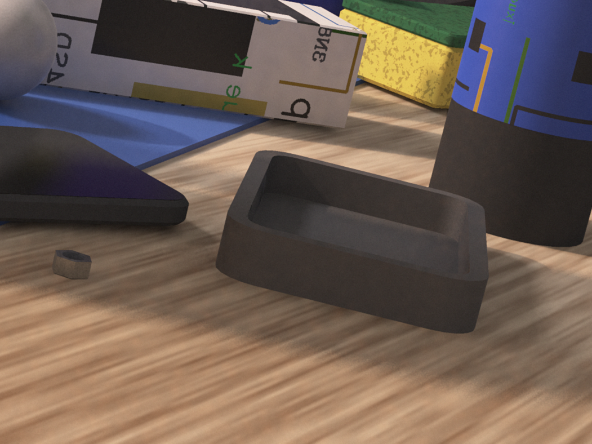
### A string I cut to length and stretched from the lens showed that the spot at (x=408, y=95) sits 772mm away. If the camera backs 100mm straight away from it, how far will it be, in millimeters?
872mm.

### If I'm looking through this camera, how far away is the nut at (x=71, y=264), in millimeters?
456mm.

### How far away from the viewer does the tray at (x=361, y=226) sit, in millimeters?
557mm.

